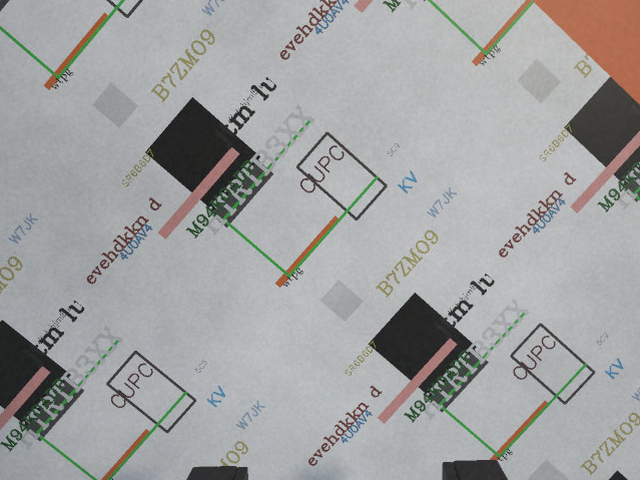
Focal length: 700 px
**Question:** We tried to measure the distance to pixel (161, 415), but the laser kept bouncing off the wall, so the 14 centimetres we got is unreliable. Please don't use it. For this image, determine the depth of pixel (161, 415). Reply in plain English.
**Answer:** The camera is separated from pixel (161, 415) by 19 centimetres.

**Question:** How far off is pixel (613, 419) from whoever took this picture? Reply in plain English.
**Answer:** Along the camera's viewing axis, pixel (613, 419) is 19 centimetres out.

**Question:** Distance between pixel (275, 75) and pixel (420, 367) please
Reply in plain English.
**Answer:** Taking depth into account, pixel (275, 75) and pixel (420, 367) are 8.6 centimetres apart.

